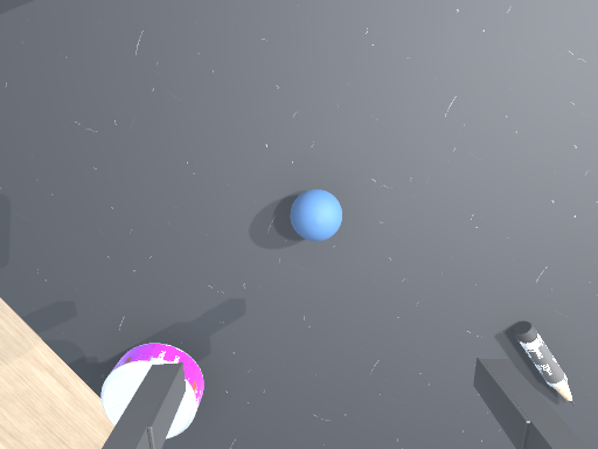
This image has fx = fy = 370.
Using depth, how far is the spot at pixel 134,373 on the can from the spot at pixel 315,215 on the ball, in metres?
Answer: 0.208 metres
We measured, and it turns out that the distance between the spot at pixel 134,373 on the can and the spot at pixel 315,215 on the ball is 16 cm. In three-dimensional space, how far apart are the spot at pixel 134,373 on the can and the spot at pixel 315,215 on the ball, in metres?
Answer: 0.16 metres
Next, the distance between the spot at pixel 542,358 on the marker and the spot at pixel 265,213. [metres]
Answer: 0.213 metres
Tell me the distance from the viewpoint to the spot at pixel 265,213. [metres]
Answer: 0.239 metres
